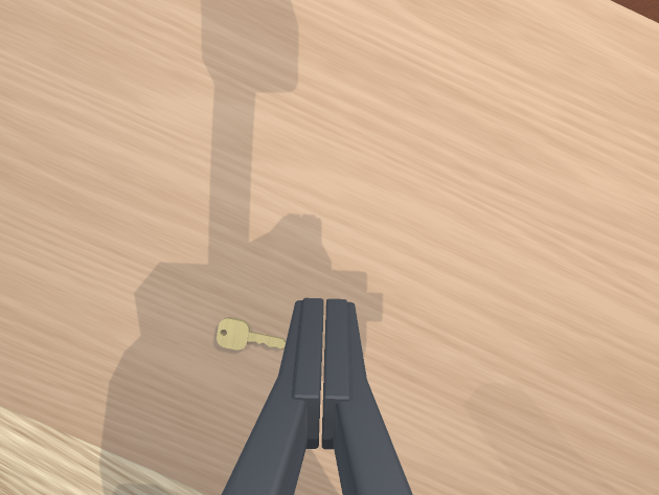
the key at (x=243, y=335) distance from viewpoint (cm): 24
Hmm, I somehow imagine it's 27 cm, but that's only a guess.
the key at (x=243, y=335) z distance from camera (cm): 24
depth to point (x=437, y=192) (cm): 22
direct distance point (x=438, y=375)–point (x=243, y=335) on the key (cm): 12
